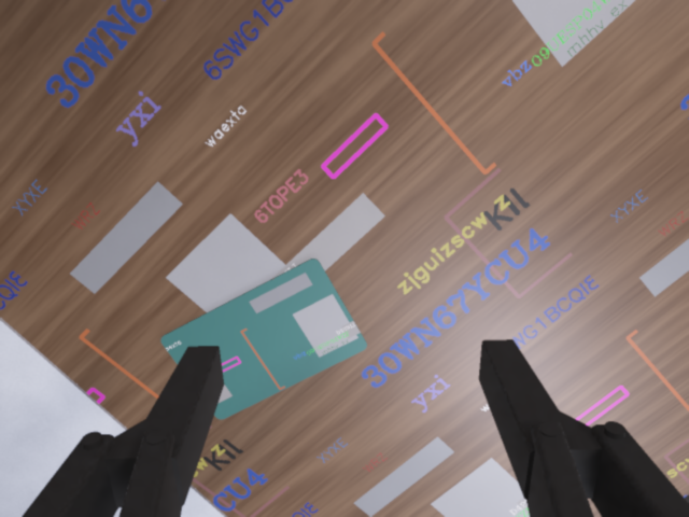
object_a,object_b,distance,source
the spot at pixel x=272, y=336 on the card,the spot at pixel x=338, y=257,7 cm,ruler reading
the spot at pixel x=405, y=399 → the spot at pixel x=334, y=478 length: 8 cm.
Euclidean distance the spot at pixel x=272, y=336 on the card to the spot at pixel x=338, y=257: 7 cm.
